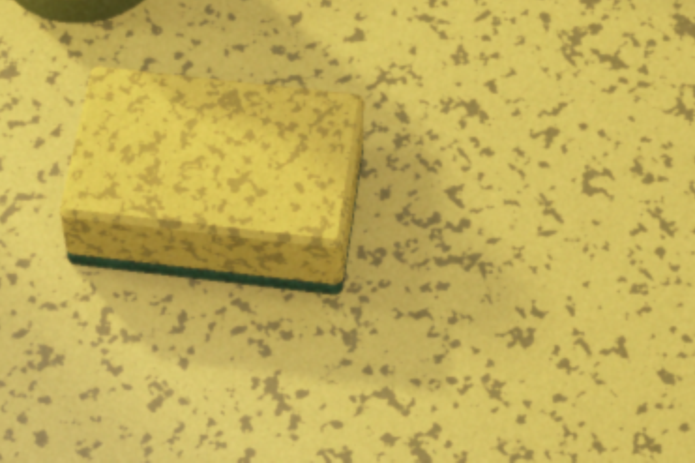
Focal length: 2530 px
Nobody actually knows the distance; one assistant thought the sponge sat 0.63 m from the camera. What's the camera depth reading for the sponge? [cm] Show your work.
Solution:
Physical size: about 9.2 cm
Opposite edges: (71, 162), (356, 196)
Size in the image = sqrt((356 - 71)^2 + (196 - 162)^2) = 287 px
Distance = focal length * physical size / size in the image = 2530 * 9.2 / 287 = 81.1 cm
